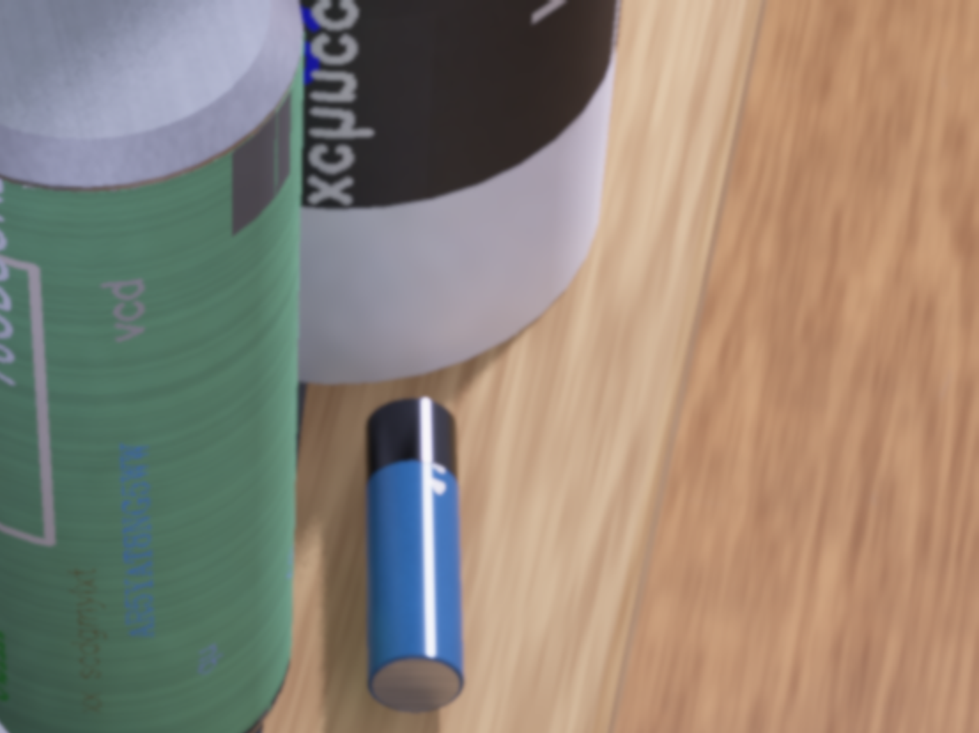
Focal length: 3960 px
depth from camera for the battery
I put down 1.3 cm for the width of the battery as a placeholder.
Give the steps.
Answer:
Actual size ≈ 1.4 cm
Opposite edges: (367, 555), (459, 554)
Size in the image = sqrt((459 - 367)^2 + (555 - 554)^2) = 92 px
Depth = focal length * actual size / size in the image = 3960 * 1.4 / 92 = 60.3 cm
